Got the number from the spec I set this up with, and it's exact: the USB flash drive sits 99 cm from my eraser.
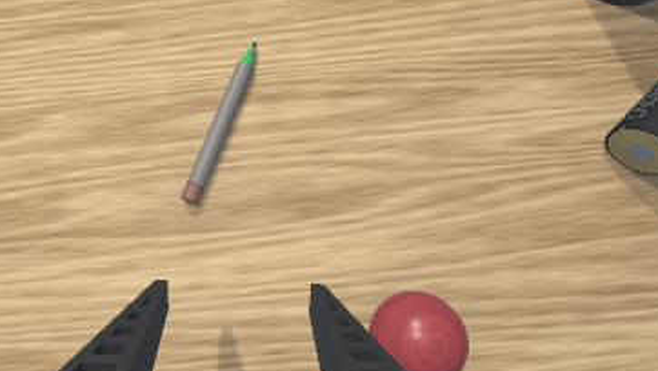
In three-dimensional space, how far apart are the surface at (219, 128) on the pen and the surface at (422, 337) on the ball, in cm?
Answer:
roughly 13.9 cm
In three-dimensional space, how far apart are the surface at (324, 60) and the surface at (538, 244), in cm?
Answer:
roughly 15.1 cm
